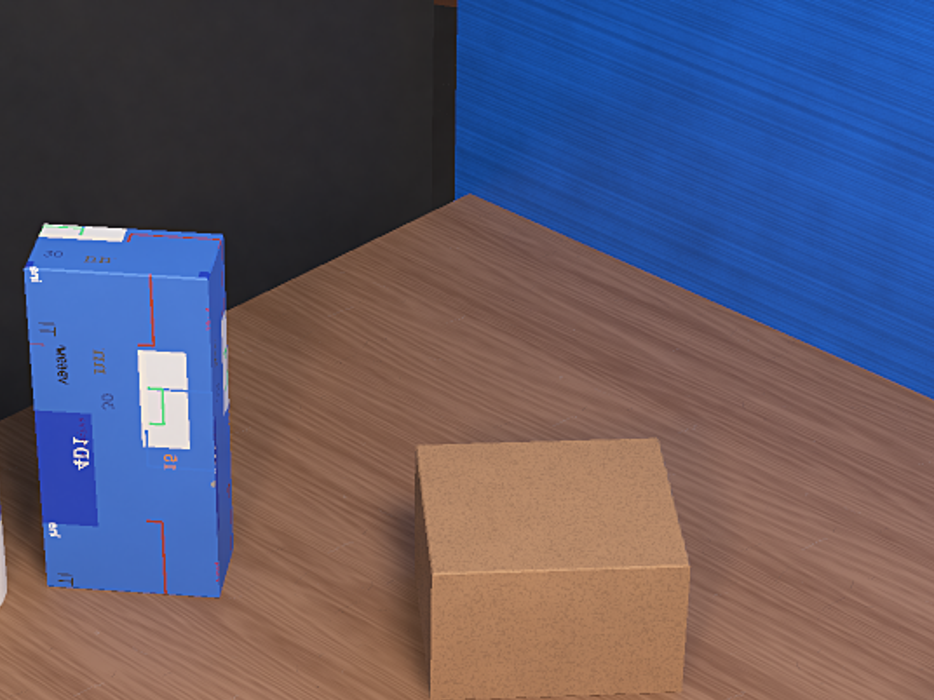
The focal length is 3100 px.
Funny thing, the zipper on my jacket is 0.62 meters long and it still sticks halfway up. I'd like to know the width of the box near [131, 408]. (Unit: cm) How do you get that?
Depth ~ 138.6 cm
Endpoints: (36, 414), (227, 407)
Size in pixels = sqrt((227 - 36)**2 + (414 - 407)**2) = 191 px
Actual size = depth * size in pixels / focal length = 138.6 * 191 / 3100 = 8.5 cm
